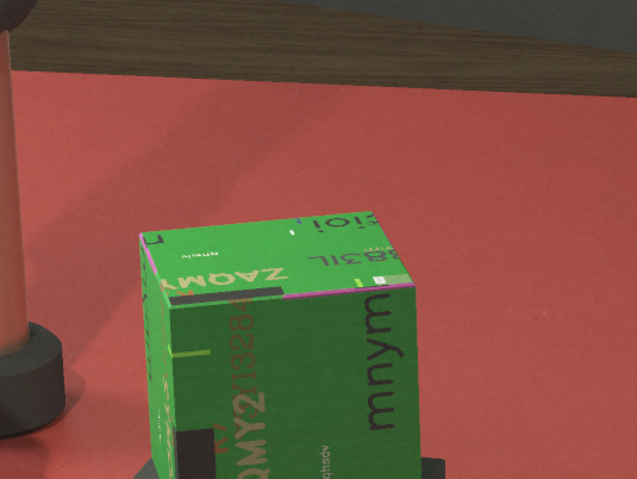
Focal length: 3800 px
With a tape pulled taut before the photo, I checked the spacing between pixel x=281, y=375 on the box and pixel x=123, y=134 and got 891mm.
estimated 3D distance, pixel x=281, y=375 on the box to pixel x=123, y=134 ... 891mm.
